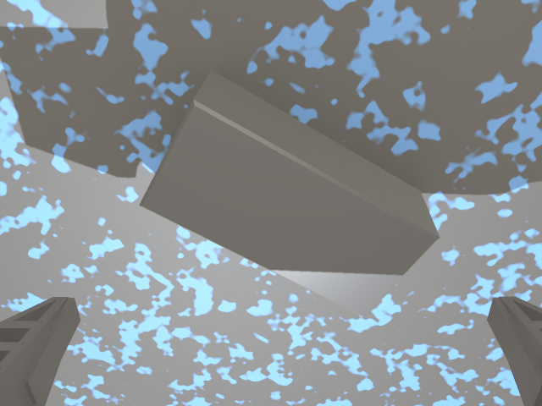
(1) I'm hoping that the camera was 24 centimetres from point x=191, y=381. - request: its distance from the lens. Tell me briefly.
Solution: Roughly 17.3 centimetres.
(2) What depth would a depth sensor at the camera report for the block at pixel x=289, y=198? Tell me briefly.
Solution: 10.6 centimetres, roughly.
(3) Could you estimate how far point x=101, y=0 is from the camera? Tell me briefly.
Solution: Approximately 11 centimetres.
